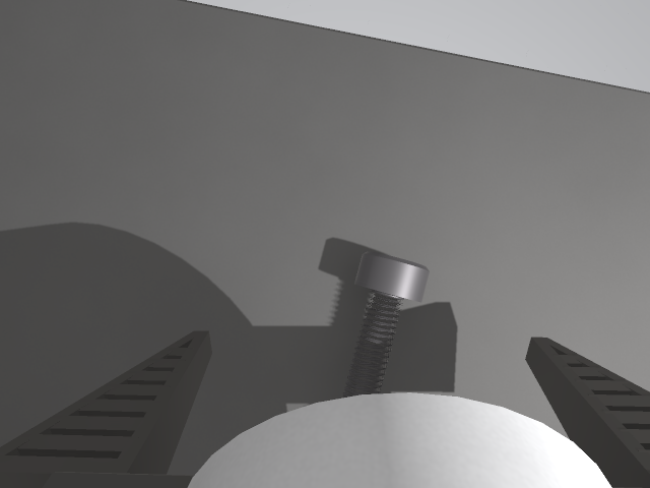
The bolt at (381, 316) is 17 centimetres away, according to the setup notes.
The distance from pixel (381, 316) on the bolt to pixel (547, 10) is 167 centimetres.
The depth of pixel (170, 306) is 19 centimetres.
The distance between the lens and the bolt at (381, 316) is 17 centimetres.
